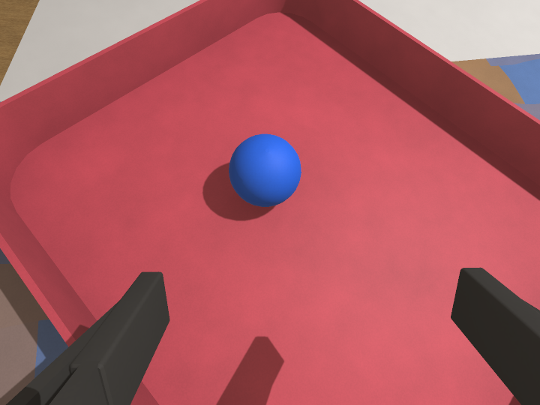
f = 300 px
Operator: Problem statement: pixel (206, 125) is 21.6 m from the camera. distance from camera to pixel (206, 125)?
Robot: It looks closer to 21.6 cm, so I'd double-check that 21.6 m.
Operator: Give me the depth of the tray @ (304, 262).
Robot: 18.1 cm.
